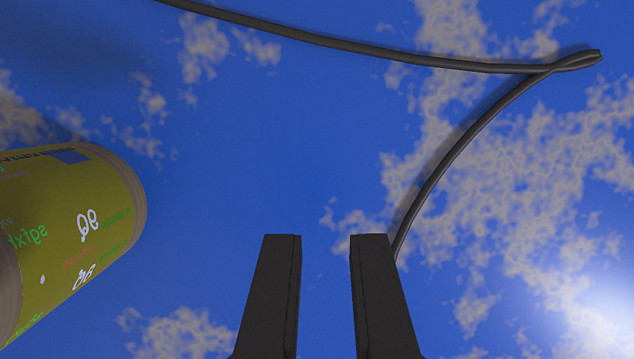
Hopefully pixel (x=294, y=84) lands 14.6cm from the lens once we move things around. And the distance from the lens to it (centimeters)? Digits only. 18.7
